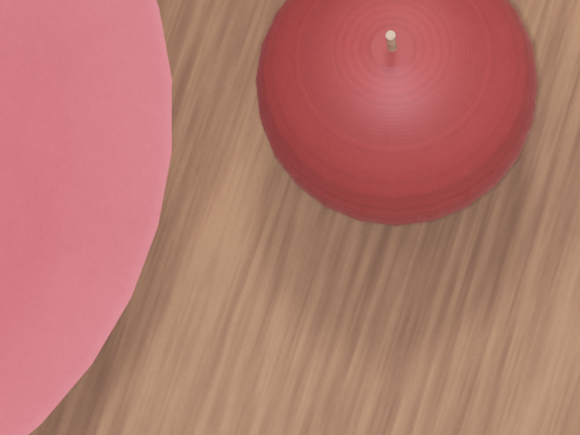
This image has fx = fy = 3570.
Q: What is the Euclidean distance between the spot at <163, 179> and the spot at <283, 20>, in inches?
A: 2
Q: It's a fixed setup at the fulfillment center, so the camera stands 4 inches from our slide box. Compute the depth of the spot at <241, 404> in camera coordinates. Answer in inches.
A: 37
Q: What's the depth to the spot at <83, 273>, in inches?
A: 37
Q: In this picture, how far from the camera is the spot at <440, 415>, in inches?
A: 37
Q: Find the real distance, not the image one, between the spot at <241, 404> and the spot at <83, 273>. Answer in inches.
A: 2
